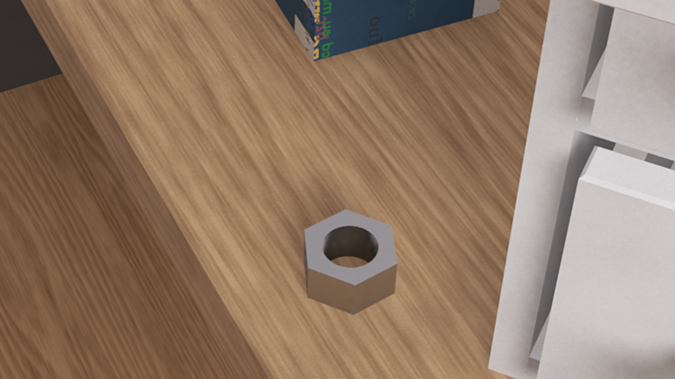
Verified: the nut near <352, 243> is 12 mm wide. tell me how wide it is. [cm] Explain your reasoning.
Physical size = 1.2 cm (from the question)
There's nothing to calculate: the width is 1.2 cm.
